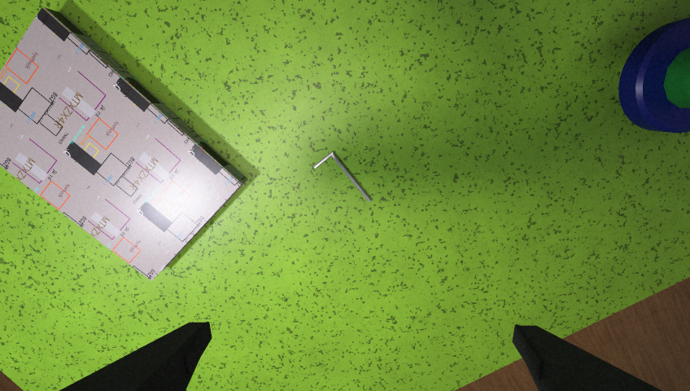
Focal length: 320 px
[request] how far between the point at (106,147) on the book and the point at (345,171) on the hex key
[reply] 206 mm
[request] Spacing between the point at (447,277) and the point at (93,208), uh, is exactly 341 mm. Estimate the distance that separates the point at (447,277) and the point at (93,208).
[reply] 341 mm
